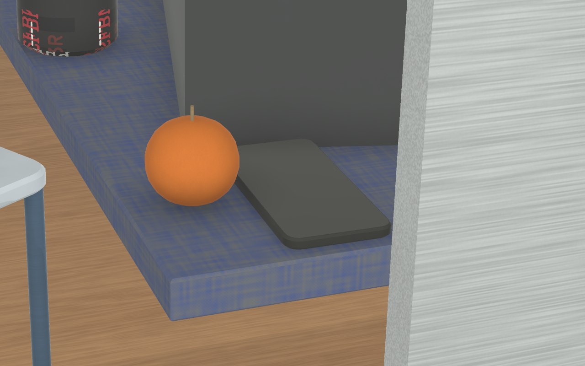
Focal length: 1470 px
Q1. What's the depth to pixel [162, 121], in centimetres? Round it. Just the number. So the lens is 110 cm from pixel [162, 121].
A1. 110

